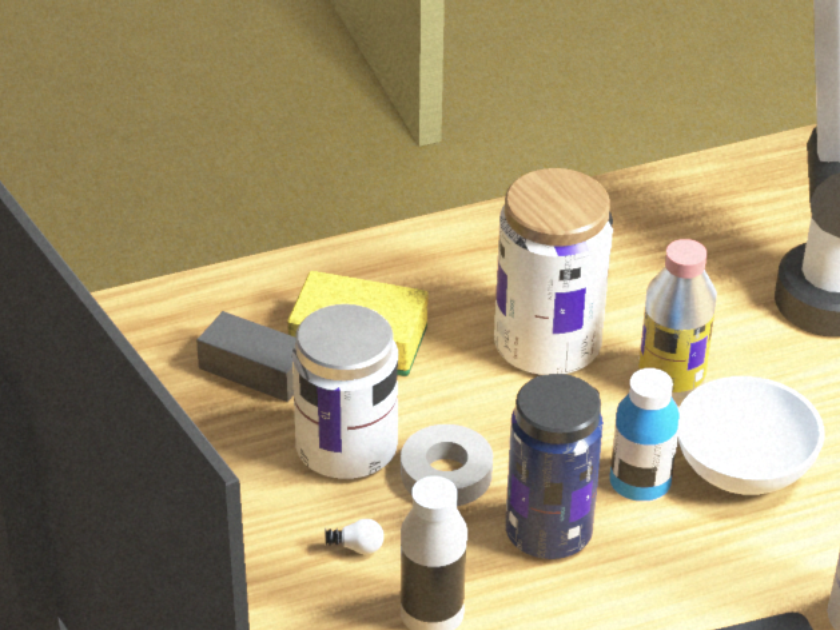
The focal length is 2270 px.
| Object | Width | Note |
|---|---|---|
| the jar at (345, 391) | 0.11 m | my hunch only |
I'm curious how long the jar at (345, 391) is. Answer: It comes to about 0.13 m.
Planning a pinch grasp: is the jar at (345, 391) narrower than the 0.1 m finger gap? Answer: Yes
